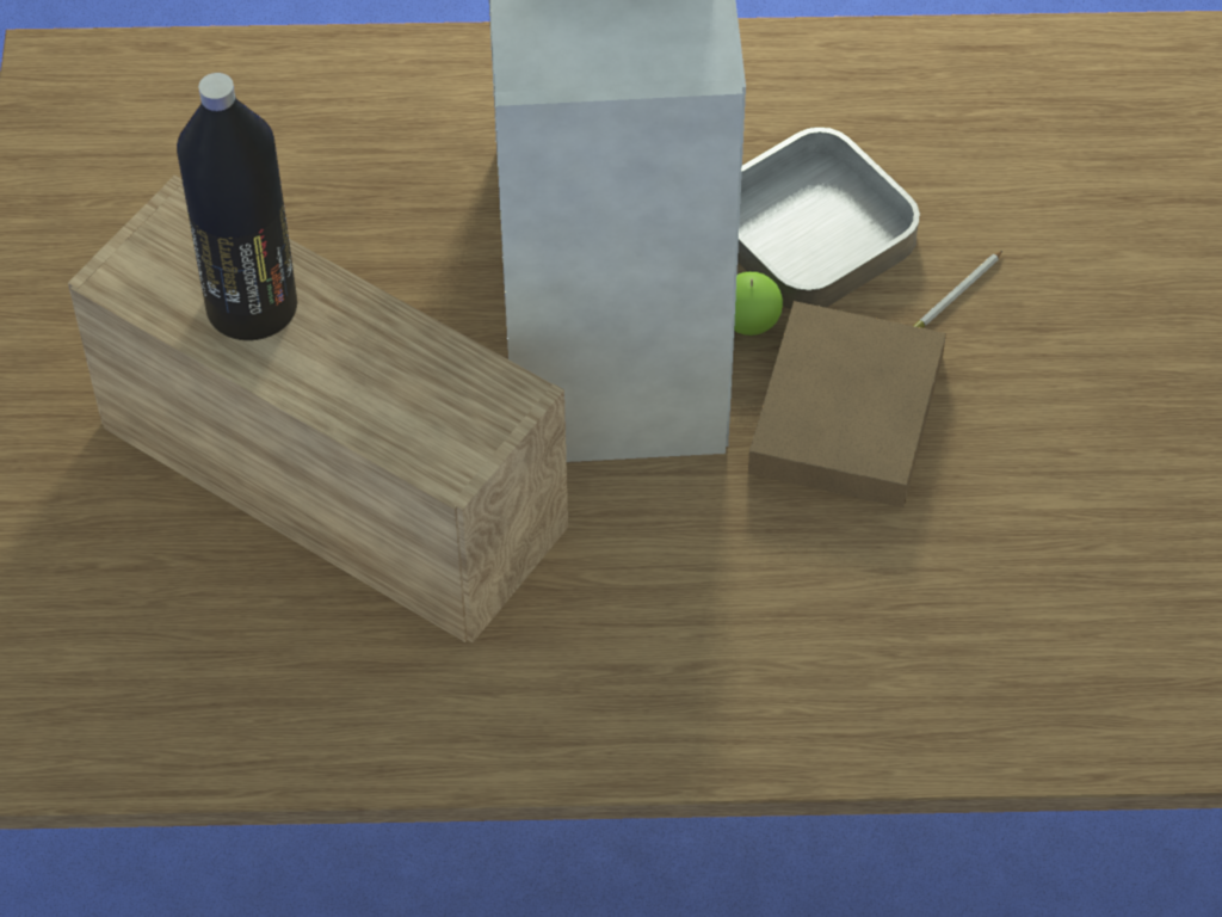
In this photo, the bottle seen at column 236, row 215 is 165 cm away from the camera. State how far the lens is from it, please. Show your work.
Depth ≈ 165.0 cm (given)
Answer: 165.0 cm
